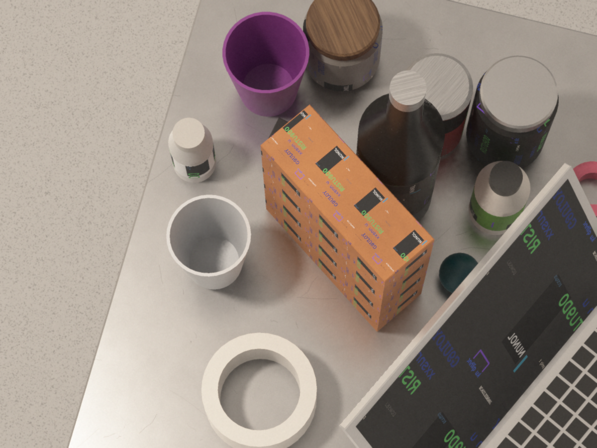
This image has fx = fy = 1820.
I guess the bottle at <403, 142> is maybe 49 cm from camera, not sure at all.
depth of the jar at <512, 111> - 165 cm
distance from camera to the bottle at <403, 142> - 155 cm
